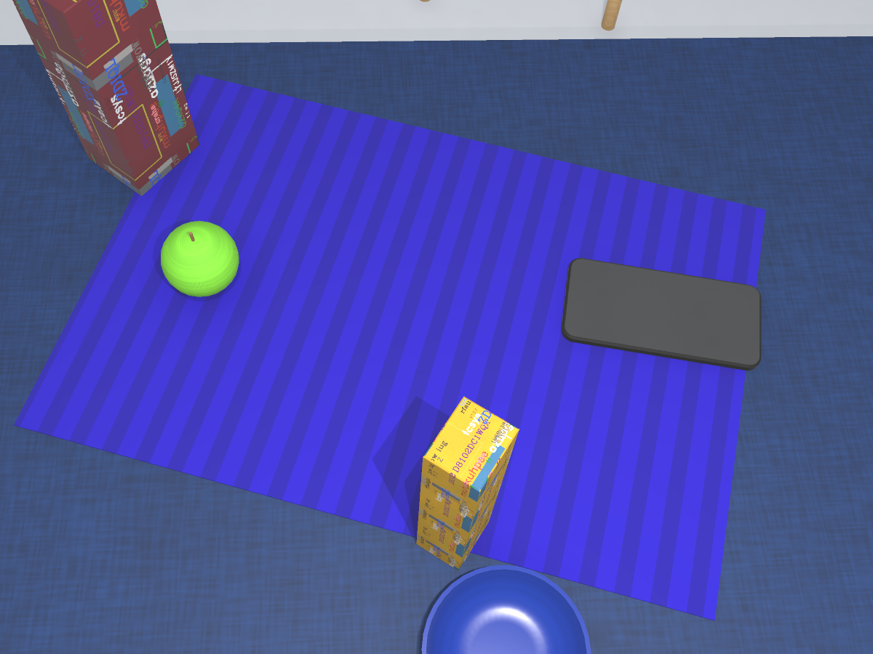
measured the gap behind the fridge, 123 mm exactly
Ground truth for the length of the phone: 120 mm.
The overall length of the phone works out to 120 mm.
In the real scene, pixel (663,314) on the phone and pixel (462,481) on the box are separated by 243 mm, point to point.
